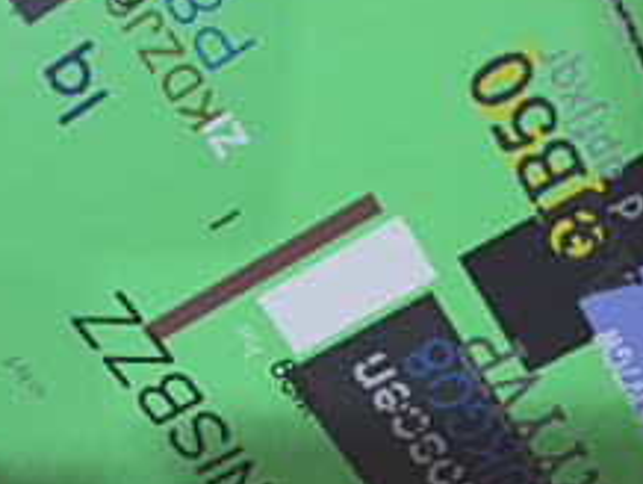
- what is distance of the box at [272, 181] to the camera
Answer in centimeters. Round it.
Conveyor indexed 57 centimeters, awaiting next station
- That's 9 centimeters.
